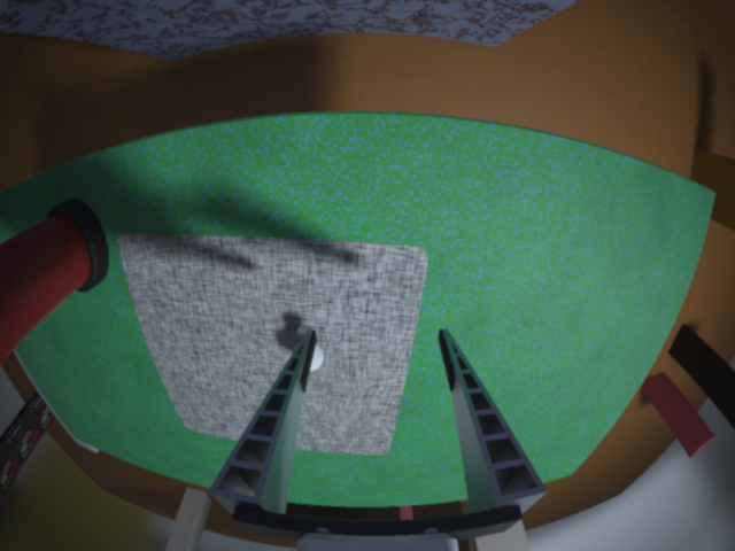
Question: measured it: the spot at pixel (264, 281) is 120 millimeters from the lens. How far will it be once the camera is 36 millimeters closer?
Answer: 84 millimeters

